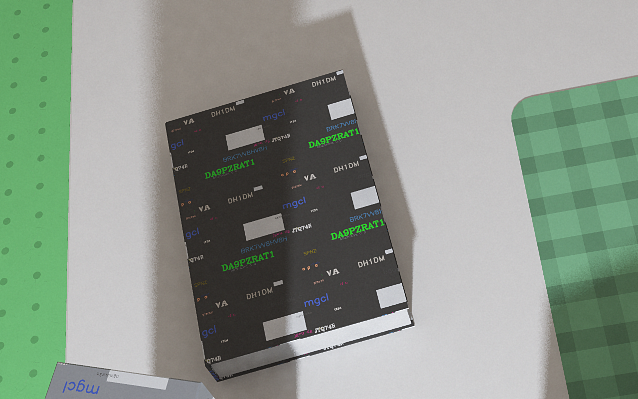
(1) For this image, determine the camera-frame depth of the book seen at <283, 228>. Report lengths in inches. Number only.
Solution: 29.4
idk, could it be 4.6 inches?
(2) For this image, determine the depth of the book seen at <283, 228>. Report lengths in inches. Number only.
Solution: 29.4
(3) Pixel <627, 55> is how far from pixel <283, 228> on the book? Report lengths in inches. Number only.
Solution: 10.3
